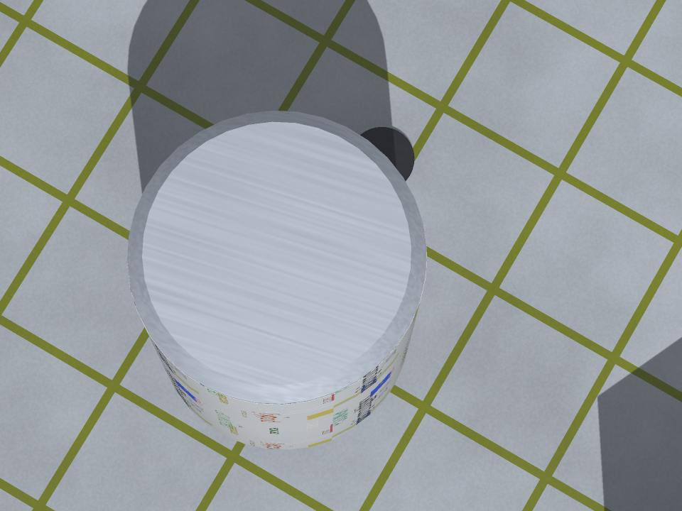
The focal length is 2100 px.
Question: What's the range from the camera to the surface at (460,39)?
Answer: 641 mm or so.

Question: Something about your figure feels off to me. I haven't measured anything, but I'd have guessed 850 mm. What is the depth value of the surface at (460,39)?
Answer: The depth is 641 mm.

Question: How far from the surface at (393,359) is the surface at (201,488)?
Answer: roughly 103 mm

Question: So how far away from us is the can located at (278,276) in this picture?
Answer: About 514 mm from the camera.

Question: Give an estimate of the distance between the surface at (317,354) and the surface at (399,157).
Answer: Roughly 135 mm in a straight line.

